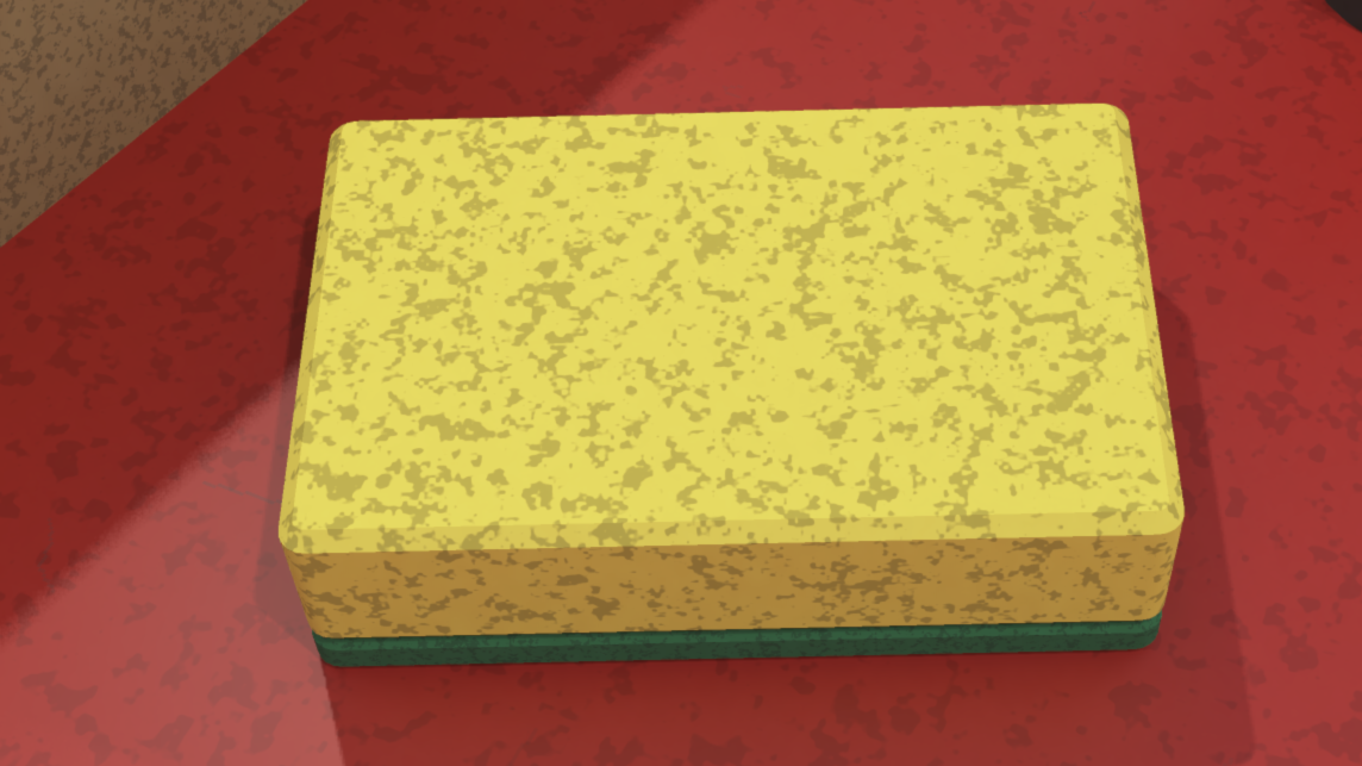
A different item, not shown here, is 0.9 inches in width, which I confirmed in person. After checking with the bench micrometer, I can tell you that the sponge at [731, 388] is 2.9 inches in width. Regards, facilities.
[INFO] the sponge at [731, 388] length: 4.2 inches
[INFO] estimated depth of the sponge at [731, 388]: 11.3 inches
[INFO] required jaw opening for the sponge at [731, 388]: 2.9 inches
